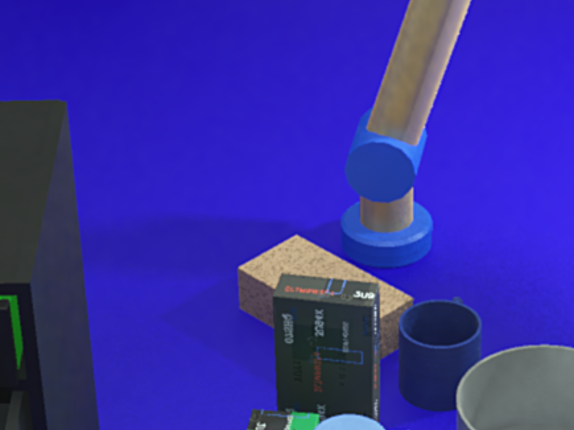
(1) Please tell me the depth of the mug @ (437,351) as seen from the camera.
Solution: 2 metres
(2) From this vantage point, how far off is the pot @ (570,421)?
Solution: 2 metres
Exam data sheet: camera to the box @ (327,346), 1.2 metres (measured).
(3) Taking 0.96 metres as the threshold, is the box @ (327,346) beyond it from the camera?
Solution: yes
